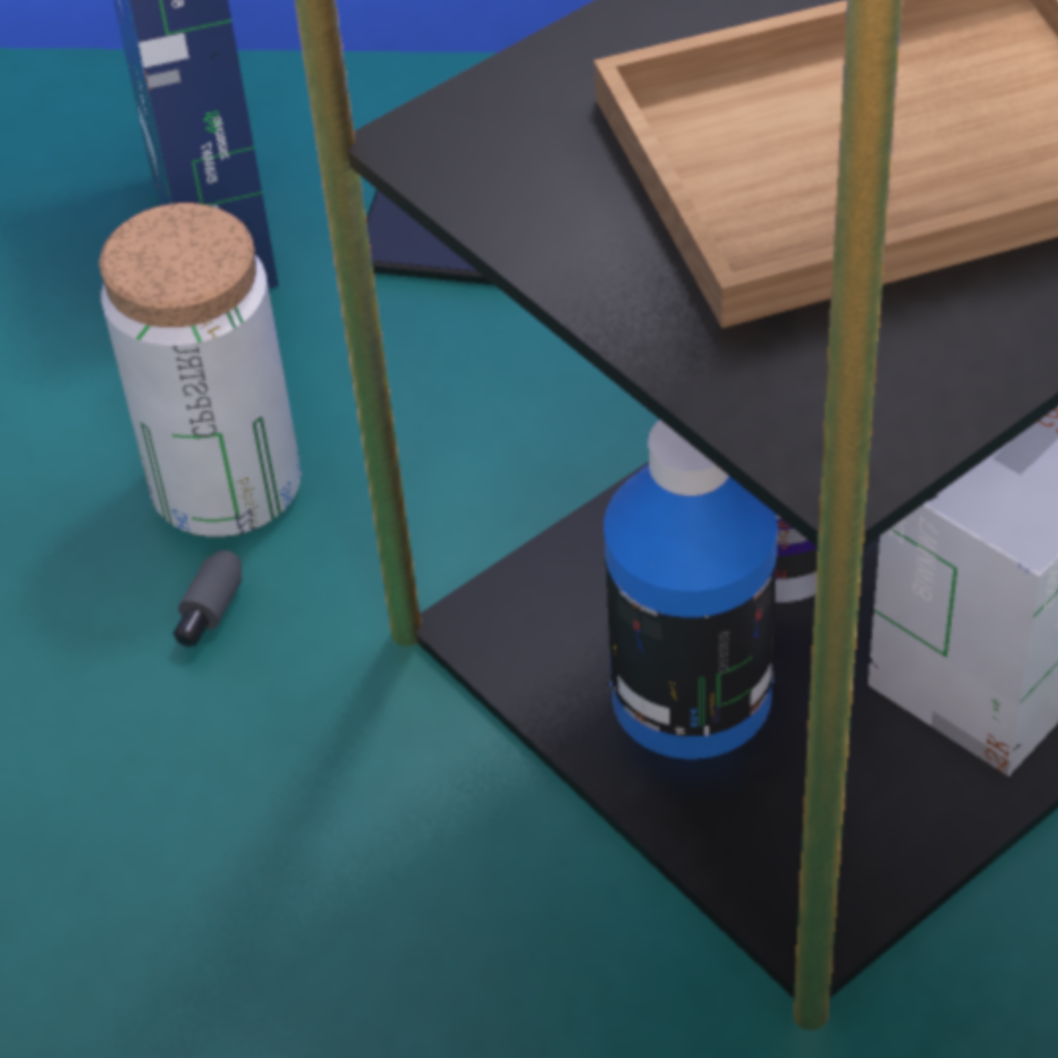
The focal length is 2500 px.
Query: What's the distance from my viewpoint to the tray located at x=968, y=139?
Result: approx. 84.2 cm
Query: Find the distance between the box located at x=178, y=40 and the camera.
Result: approx. 105.7 cm
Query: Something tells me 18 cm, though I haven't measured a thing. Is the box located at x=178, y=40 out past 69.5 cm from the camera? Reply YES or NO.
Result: YES
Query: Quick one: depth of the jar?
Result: approx. 99.3 cm
